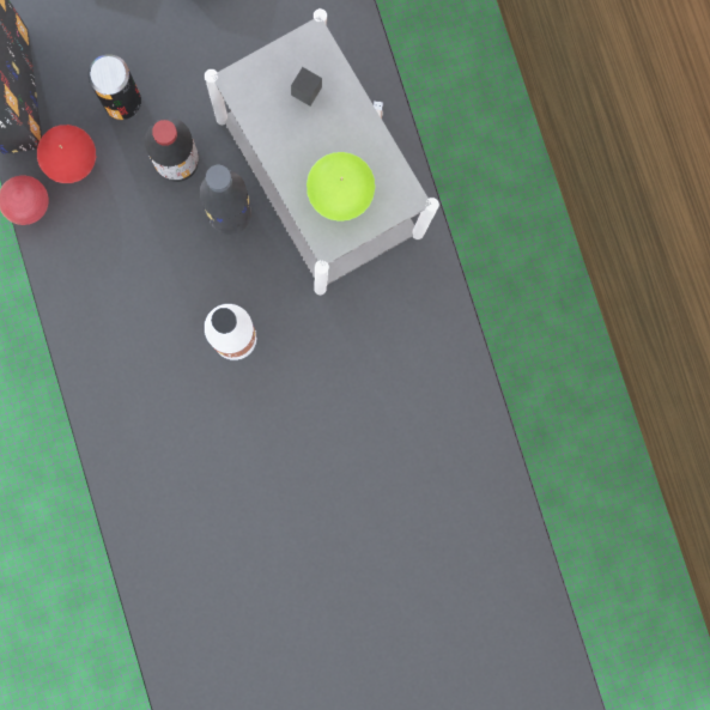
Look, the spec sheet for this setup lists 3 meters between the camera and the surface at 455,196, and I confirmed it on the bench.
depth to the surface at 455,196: 3 meters
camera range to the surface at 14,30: 2.1 meters
